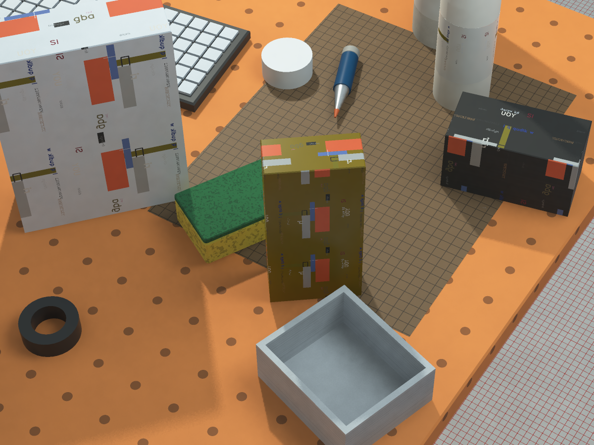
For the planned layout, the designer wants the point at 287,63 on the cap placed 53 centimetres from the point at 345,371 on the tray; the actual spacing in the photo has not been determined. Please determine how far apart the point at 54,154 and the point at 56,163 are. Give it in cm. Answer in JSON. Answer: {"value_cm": 1.2}
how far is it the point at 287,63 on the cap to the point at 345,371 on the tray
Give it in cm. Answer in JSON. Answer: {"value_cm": 38.4}
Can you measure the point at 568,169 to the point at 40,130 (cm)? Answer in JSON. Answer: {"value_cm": 49.1}
